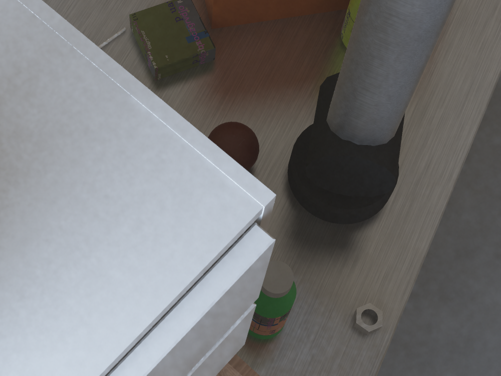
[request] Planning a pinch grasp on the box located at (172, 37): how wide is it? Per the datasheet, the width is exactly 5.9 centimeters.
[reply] 5.9 centimeters
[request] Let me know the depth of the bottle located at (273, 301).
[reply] about 60.6 centimeters
